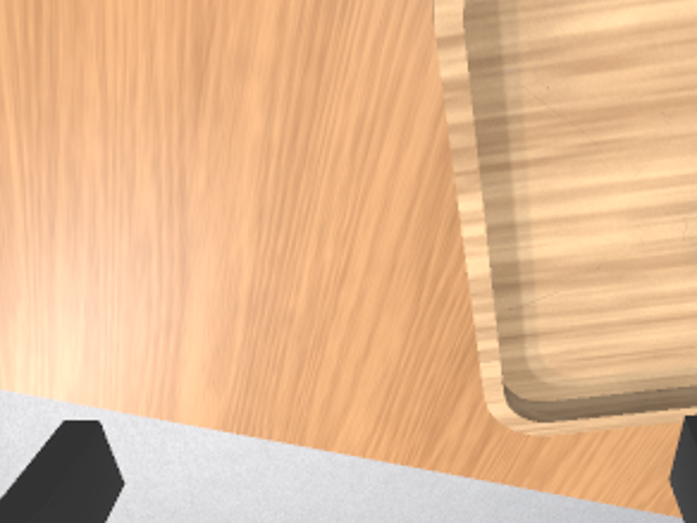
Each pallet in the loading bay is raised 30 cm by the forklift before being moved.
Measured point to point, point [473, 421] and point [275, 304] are 8 cm apart.
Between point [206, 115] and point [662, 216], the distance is 13 cm.
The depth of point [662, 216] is 19 cm.
